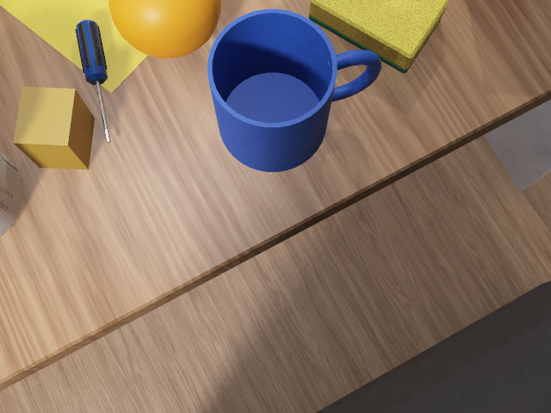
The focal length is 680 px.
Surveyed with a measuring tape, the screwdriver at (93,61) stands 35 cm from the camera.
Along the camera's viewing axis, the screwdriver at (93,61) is 35 cm out.
